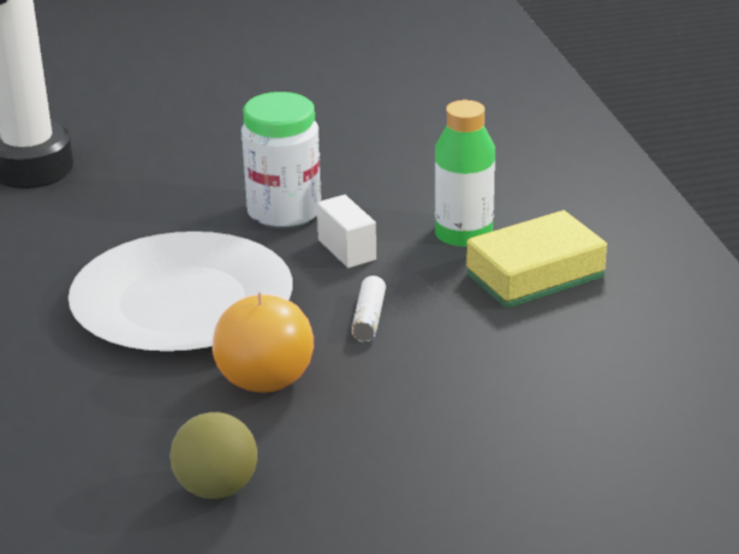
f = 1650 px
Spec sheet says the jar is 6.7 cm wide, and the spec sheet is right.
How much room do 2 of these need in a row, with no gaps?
13.4 cm
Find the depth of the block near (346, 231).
147.5 cm
